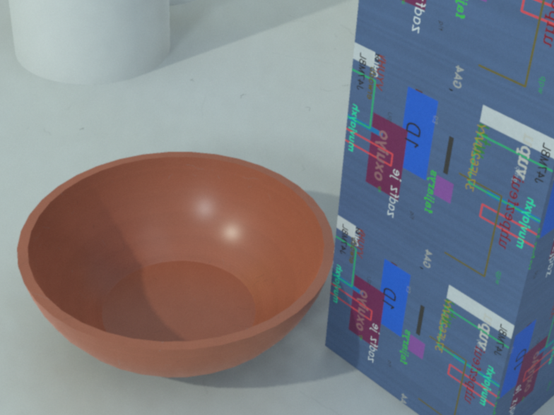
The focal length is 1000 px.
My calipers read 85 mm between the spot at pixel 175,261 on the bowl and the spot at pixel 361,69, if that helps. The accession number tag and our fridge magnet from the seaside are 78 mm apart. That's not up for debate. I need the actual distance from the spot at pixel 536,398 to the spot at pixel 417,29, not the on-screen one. Straight line: 88 mm.
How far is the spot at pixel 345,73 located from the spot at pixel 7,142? Straight line: 114 mm.
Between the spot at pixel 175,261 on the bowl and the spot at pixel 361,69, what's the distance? I get 85 mm.
